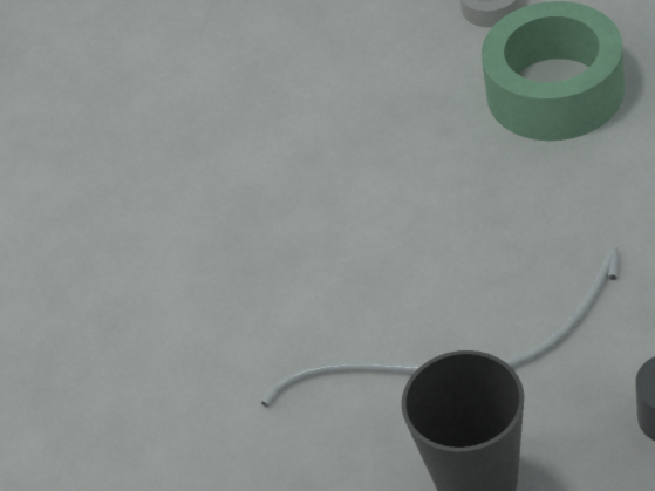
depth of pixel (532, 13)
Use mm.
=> 1418
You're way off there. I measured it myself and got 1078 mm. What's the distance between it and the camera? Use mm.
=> 1078
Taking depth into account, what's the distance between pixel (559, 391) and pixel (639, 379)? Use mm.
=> 55
